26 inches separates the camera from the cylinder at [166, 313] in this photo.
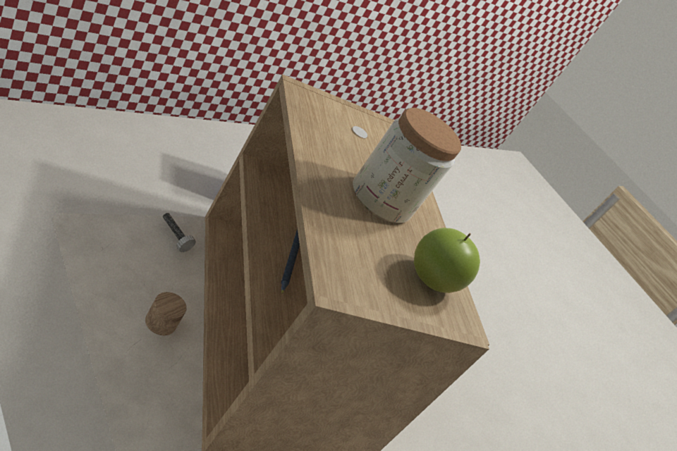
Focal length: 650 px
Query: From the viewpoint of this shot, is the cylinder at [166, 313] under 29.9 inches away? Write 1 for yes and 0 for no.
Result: 1
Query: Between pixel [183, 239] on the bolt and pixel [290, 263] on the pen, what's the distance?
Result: 6.8 inches
